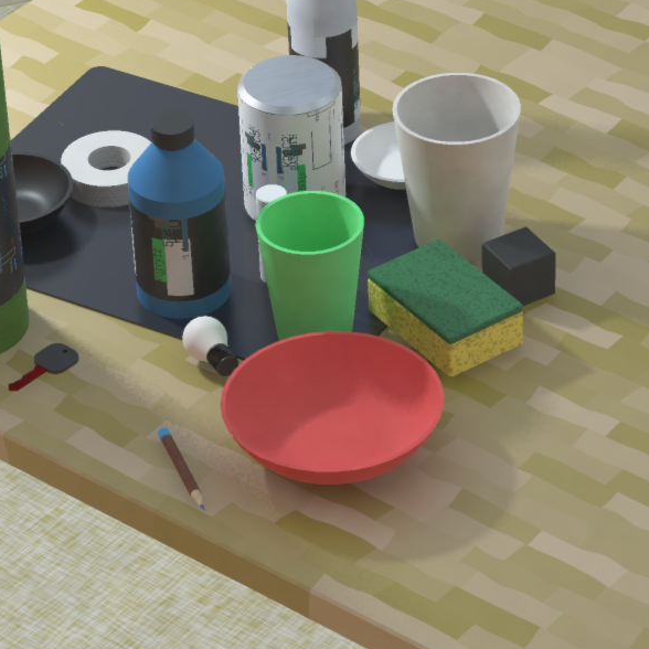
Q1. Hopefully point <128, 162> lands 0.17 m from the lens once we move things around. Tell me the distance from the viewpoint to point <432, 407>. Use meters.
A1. 2.34

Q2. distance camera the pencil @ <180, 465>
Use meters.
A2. 2.34

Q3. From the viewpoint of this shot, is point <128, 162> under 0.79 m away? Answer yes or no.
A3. no

